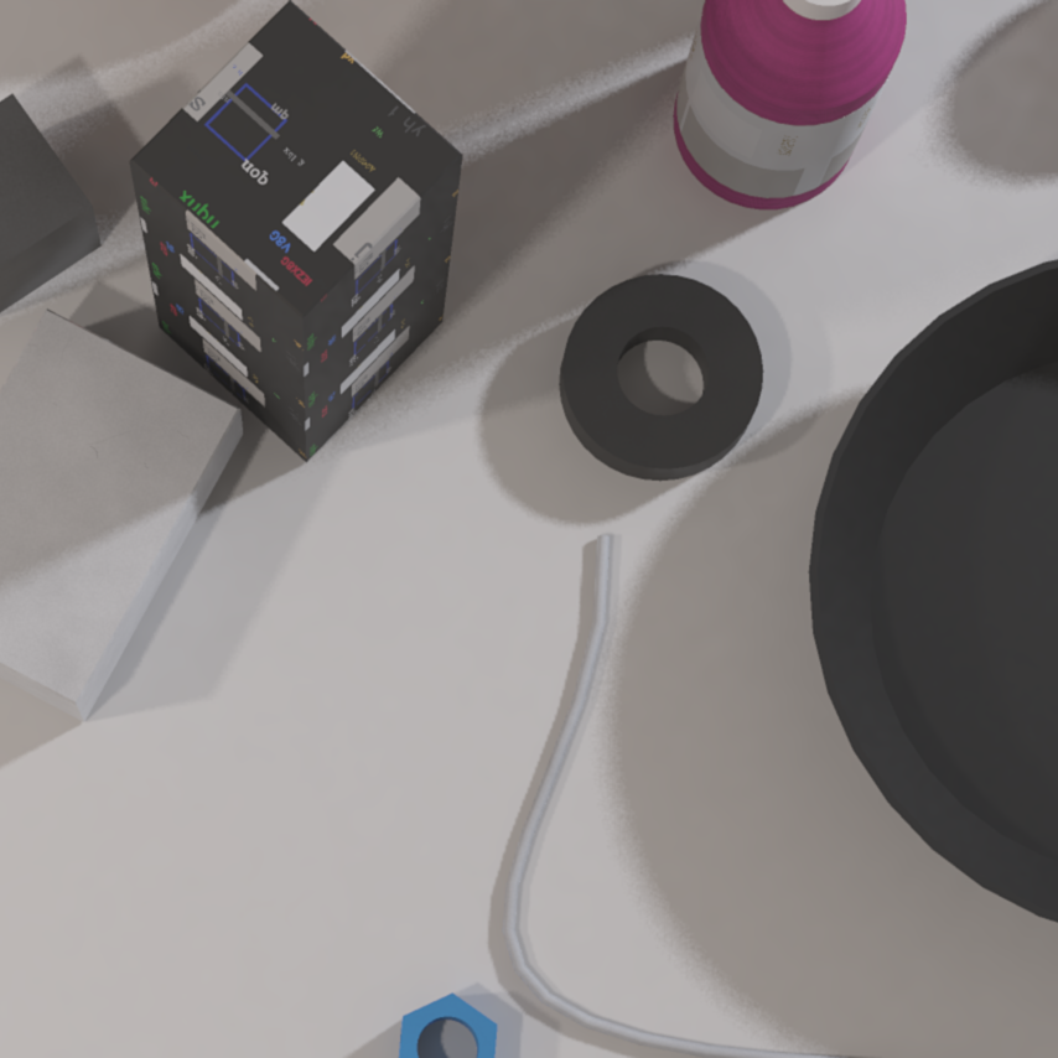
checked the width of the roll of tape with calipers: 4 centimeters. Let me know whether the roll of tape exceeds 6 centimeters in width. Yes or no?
No.
